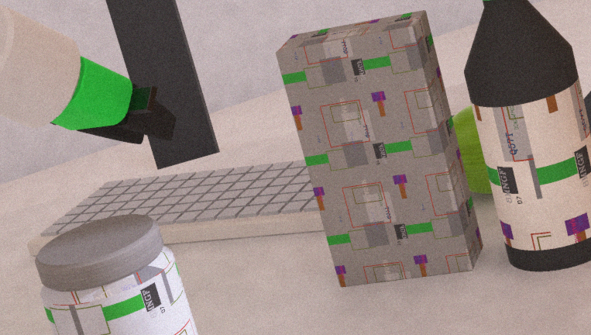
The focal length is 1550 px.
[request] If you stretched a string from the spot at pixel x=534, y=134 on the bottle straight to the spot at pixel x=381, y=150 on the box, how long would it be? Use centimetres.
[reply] That's roughly 10.4cm.
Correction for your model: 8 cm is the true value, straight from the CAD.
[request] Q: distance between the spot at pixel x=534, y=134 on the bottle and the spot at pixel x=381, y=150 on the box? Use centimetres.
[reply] It comes to 8cm.
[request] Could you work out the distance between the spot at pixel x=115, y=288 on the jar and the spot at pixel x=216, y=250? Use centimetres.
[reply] Straight line: 30.5cm.
